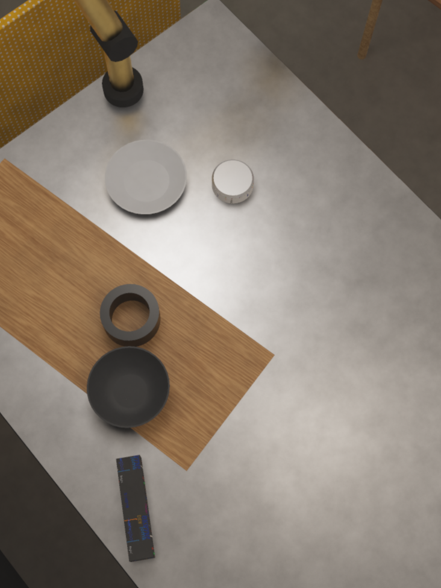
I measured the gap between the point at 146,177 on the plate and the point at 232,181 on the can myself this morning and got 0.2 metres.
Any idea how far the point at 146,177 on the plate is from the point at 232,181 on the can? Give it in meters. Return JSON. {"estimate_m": 0.2}
